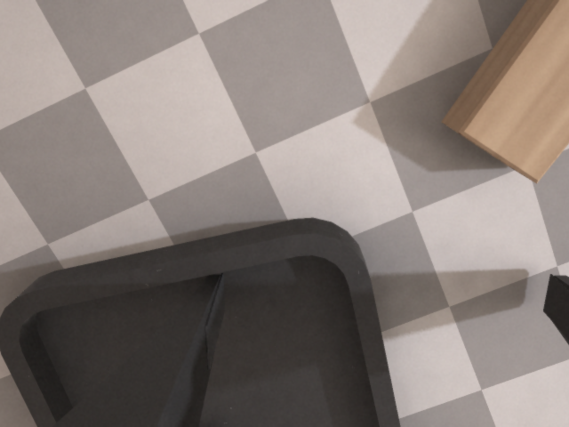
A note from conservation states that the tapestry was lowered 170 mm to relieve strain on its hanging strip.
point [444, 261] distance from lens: 163 mm
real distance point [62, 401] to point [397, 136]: 145 mm
